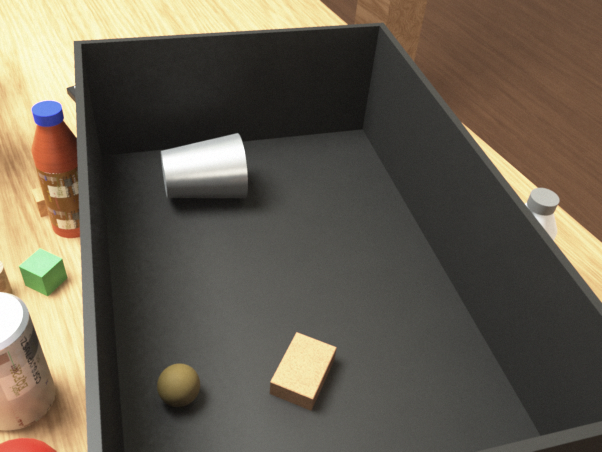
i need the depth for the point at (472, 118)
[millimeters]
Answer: ~2381 mm.
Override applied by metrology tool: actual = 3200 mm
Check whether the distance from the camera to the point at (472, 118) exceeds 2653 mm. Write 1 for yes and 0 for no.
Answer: 1
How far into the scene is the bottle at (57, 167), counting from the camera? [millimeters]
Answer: ~917 mm.
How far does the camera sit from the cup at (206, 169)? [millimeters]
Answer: ~1024 mm.
